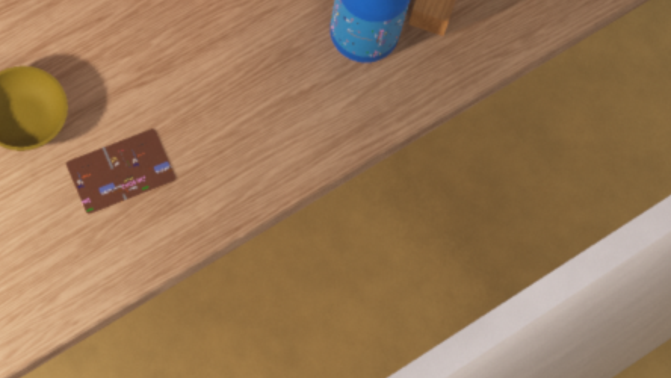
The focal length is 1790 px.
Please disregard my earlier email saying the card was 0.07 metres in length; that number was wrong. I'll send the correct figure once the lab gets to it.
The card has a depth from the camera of 1.61 metres.
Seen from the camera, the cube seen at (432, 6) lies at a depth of 1.67 metres.
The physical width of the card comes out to 0.05 metres.
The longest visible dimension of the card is 0.09 metres.
